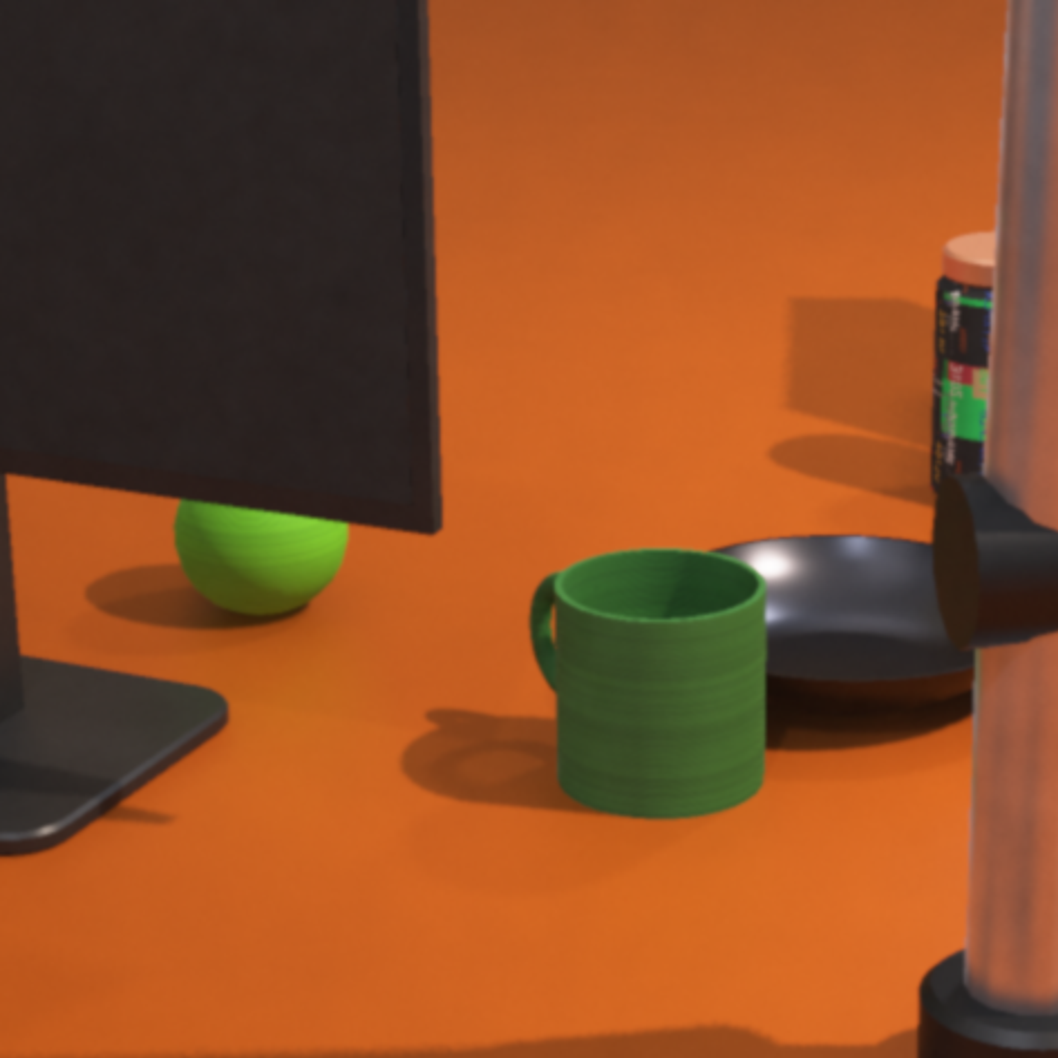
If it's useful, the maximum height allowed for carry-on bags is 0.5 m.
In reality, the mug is 0.09 m wide.
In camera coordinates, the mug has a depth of 1.21 m.
